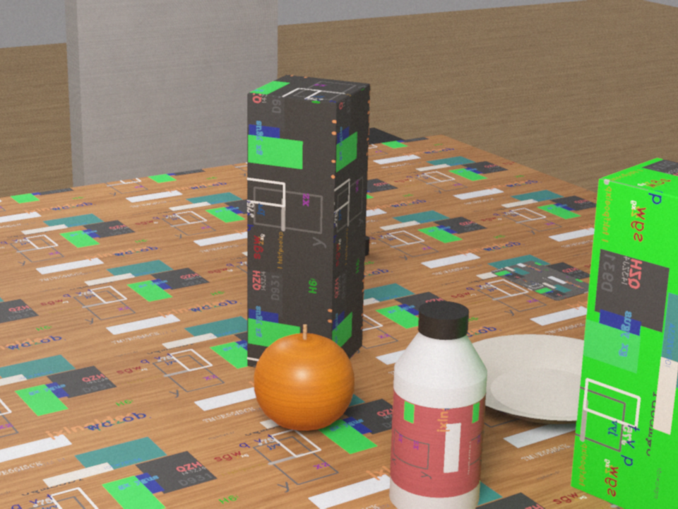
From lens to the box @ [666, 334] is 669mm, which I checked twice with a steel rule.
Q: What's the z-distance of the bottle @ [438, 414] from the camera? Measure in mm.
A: 679mm.
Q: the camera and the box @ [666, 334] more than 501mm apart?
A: Yes.
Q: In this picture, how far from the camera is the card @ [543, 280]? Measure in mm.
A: 1039mm.
